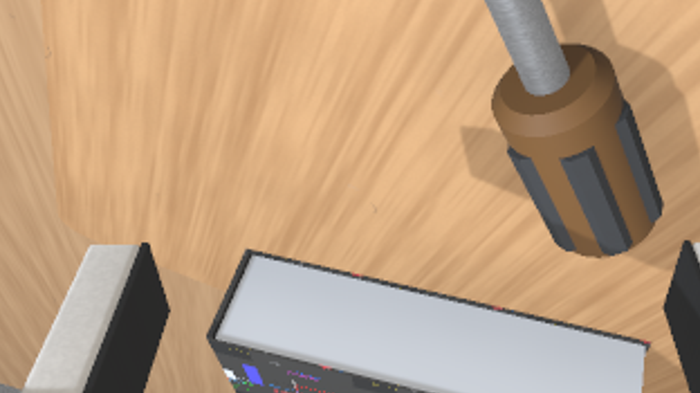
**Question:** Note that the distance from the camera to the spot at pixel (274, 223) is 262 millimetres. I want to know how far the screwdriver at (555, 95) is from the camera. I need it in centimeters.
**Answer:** 14.2 cm.

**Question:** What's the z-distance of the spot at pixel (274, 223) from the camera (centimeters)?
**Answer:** 26.2 cm.

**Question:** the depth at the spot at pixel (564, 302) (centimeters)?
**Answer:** 24.7 cm.

